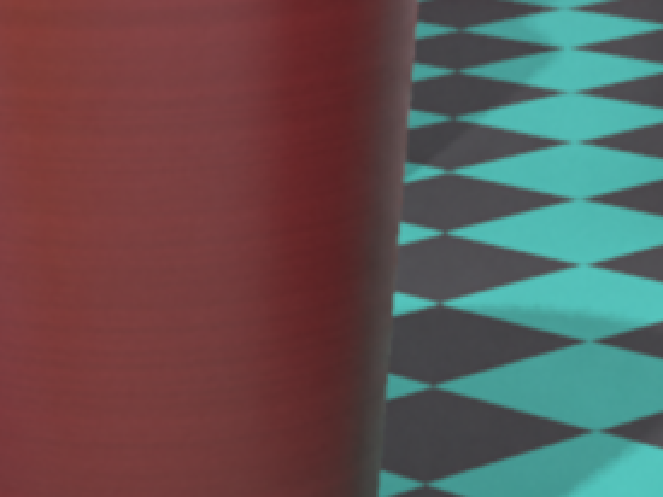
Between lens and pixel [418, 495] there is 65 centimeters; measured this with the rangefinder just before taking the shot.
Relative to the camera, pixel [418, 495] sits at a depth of 65 centimeters.
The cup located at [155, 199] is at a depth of 52.7 centimeters.
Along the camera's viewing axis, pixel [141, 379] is 53.7 centimeters out.
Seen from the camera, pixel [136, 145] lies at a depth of 52.5 centimeters.
